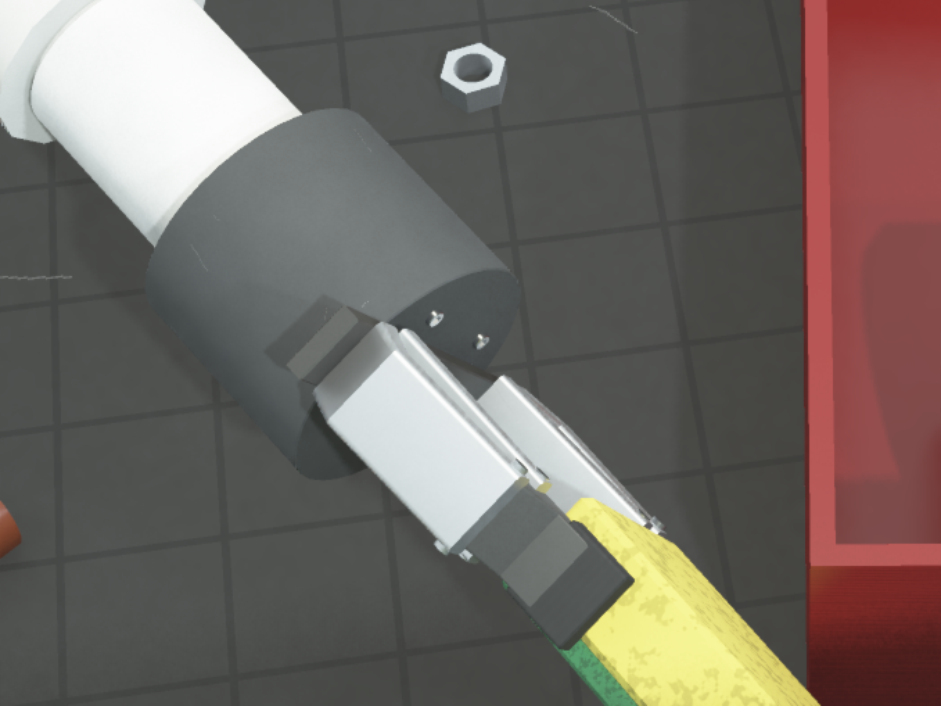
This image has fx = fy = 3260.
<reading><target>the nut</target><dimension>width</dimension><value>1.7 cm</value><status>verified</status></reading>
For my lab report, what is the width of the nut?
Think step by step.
True size ≈ 1.7 cm (as stated)
There's nothing to calculate: the width is 1.7 cm.
